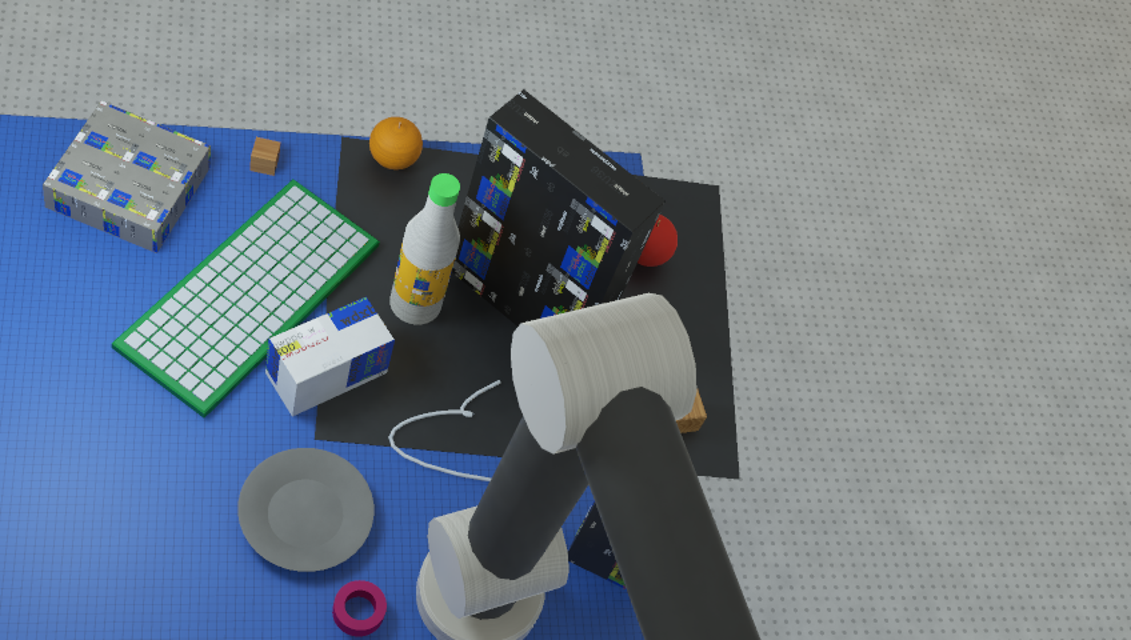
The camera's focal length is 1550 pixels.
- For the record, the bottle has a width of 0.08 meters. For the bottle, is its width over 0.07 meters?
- yes
